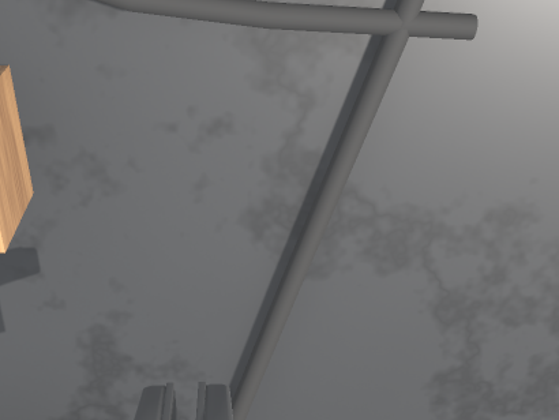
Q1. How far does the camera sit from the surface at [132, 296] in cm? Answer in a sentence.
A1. The surface at [132, 296] sits 19.1 centimeters from the camera.

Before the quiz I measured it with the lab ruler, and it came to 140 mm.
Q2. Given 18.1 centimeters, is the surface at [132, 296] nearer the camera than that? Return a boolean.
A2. true

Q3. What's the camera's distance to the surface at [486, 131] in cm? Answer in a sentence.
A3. The surface at [486, 131] is at a depth of 13.2 centimeters.

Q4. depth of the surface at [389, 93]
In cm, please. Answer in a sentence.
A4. In camera coordinates, the surface at [389, 93] has a depth of 12.7 centimeters.

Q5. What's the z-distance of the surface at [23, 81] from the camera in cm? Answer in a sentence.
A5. The camera is separated from the surface at [23, 81] by 12.1 centimeters.

